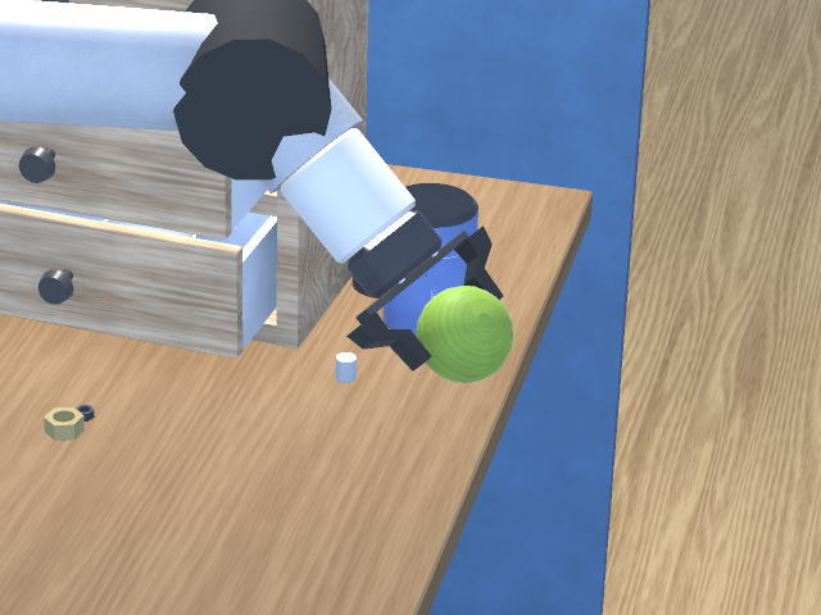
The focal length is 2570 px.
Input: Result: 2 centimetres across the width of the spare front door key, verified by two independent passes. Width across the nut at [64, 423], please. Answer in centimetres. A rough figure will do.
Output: 3 centimetres.
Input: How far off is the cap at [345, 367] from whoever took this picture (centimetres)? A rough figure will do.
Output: 200 centimetres.
